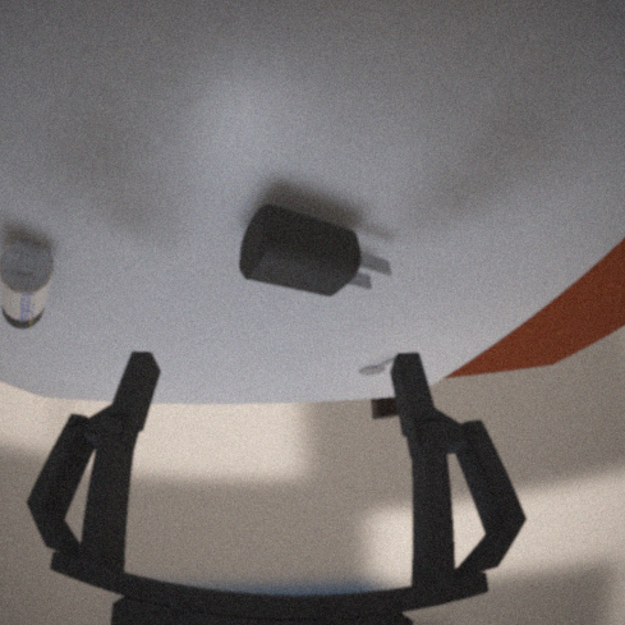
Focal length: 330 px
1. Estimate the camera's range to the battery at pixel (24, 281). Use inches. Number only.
3.8
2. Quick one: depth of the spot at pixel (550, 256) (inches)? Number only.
5.6
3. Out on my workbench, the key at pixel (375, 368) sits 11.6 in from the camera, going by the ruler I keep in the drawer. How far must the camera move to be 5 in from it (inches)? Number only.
6.6
